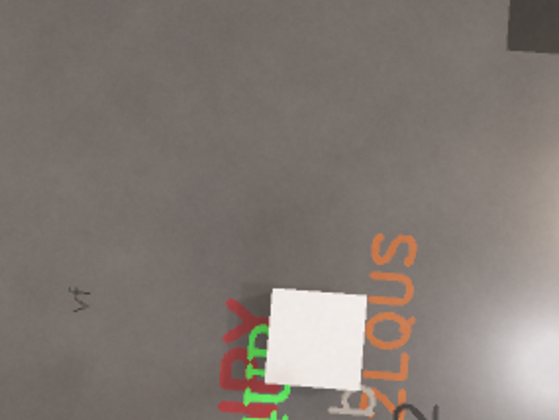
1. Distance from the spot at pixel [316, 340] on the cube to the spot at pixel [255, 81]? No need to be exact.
0.1 metres
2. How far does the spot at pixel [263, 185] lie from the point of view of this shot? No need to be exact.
0.28 metres
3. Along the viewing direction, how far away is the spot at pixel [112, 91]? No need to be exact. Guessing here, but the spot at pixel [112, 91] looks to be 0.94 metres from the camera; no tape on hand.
0.29 metres
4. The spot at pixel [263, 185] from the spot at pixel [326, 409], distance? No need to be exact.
0.08 metres
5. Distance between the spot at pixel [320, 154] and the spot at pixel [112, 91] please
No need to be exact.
0.08 metres
